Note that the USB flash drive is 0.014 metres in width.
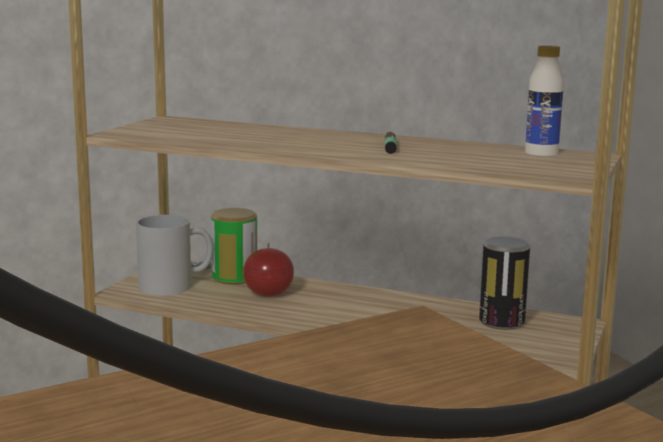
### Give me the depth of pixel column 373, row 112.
~2.91 metres

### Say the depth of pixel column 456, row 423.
~0.338 metres

